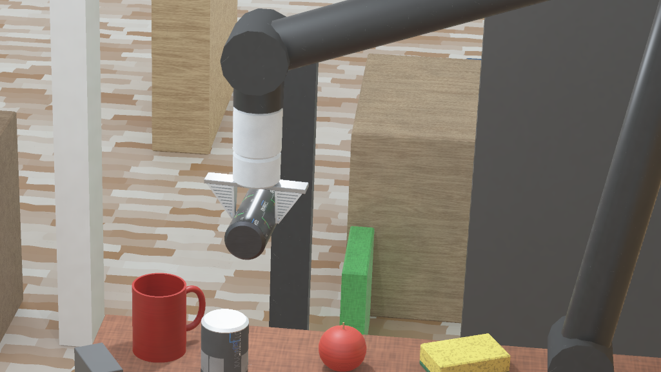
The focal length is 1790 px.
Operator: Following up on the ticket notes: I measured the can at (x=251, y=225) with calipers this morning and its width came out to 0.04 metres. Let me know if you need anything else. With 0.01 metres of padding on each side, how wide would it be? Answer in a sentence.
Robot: That would be 0.06 metres.
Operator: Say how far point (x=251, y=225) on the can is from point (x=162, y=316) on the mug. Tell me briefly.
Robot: Straight line: 0.3 metres.
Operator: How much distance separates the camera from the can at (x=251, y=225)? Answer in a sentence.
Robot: The camera is 1.72 metres from the can at (x=251, y=225).
